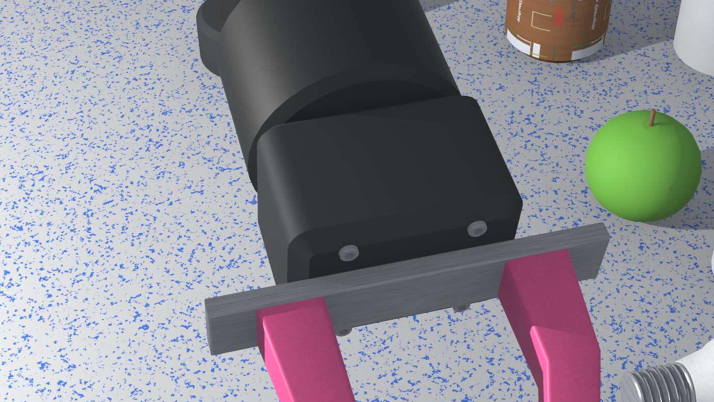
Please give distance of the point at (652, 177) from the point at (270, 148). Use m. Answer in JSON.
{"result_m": 0.362}
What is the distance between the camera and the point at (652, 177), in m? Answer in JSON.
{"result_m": 0.642}
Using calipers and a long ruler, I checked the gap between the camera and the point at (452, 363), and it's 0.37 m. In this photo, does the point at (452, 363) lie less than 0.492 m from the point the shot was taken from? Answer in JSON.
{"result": true}
